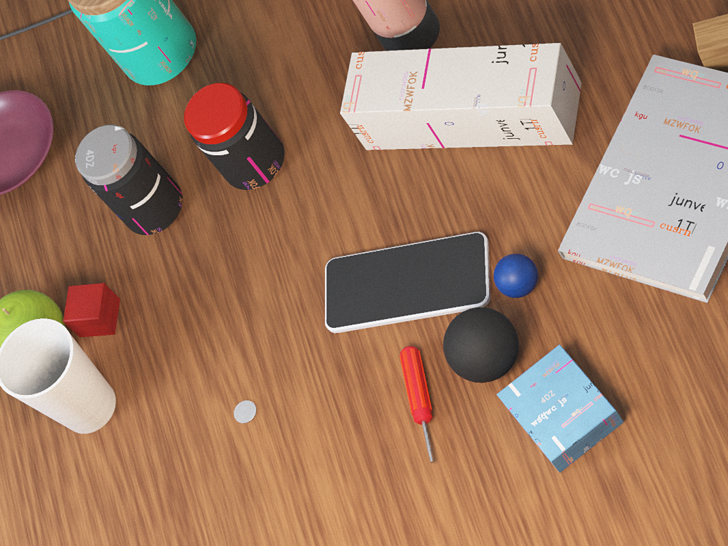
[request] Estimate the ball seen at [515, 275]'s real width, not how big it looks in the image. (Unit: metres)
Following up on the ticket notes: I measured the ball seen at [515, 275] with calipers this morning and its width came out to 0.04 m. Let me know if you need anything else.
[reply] 0.04 m
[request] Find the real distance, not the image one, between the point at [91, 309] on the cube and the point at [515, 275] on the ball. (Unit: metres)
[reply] about 0.44 m
